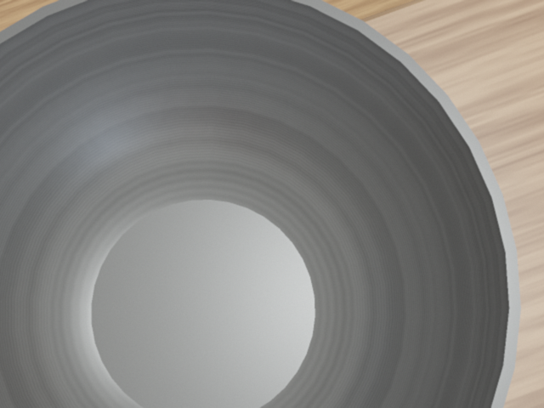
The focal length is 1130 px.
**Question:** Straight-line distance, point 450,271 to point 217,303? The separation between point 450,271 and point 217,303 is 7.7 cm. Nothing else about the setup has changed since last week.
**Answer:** 7.7 cm.

